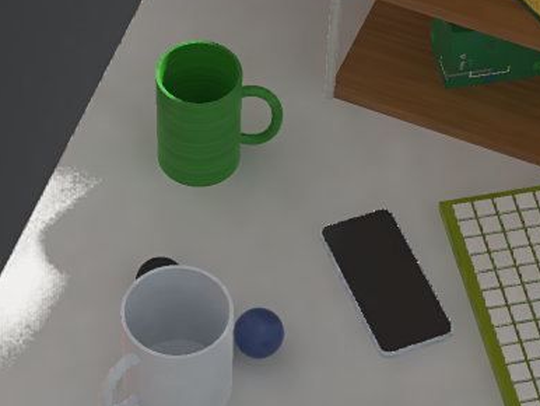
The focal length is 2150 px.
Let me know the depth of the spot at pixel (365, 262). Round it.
1.9 meters
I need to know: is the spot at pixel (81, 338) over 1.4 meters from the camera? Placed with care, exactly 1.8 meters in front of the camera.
Yes
